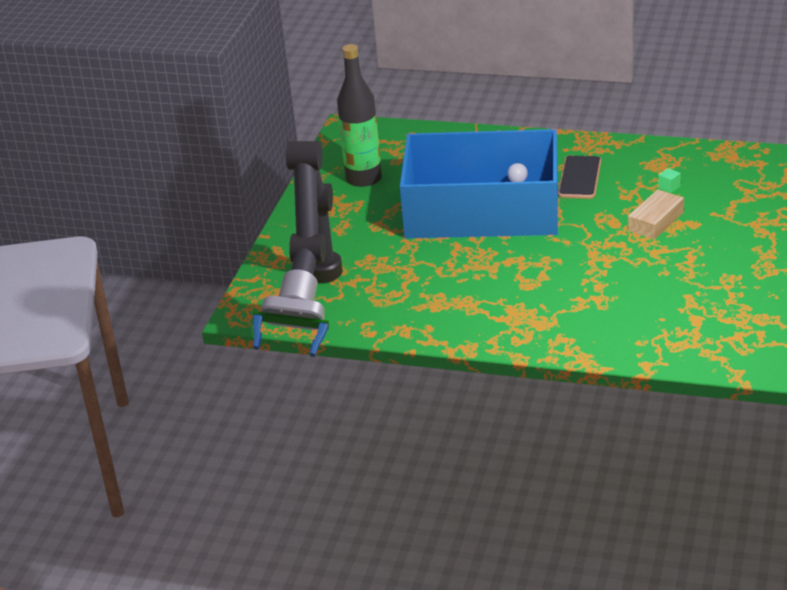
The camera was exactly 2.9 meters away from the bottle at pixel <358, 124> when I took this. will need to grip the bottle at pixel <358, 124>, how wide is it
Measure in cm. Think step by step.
Depth ≈ 290.0 cm, as given
Edges: (339, 117), (375, 113)
Span in pixels = sqrt((375 - 339)^2 + (117 - 113)^2) = 36 px
Focal length ≈ 1680 px
True span = depth * span in pixels / focal length = 290.0 * 36 / 1680 = 6.2 cm
